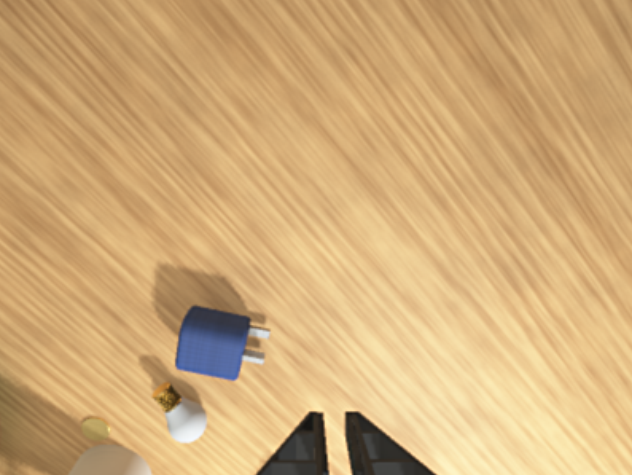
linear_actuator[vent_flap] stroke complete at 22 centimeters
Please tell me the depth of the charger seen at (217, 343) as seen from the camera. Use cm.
roughly 29 centimeters
